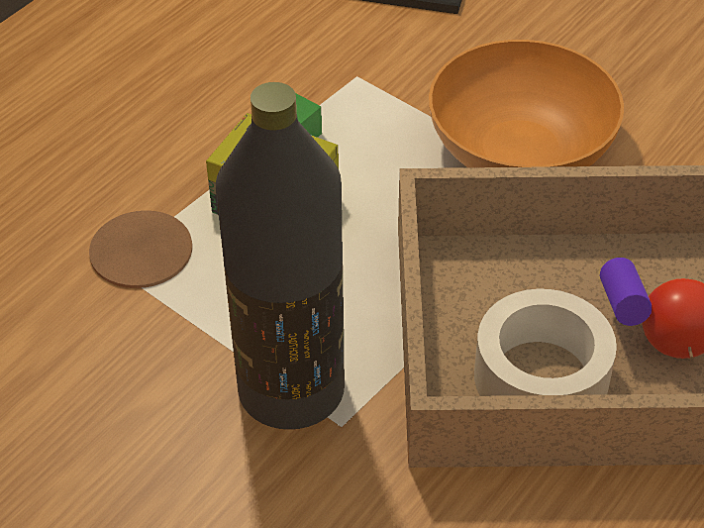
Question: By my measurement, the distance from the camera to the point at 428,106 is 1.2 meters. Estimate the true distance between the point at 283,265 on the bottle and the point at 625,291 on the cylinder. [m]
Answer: Straight line: 0.268 meters.

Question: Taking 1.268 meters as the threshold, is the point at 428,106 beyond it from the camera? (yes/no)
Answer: No

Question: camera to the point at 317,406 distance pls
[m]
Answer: 0.96 meters from the camera.

